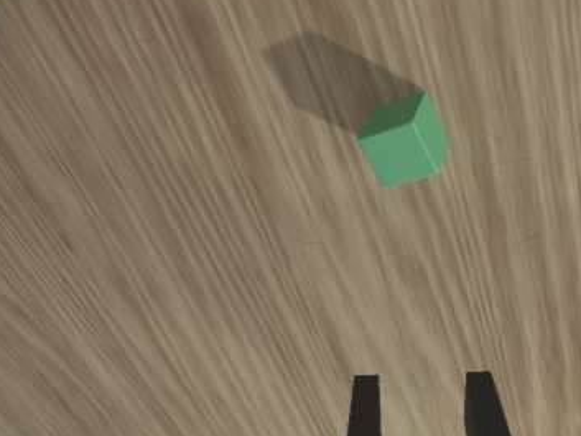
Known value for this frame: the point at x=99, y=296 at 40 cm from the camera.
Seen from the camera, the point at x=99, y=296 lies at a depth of 40 cm.
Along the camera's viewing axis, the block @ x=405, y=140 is 23 cm out.
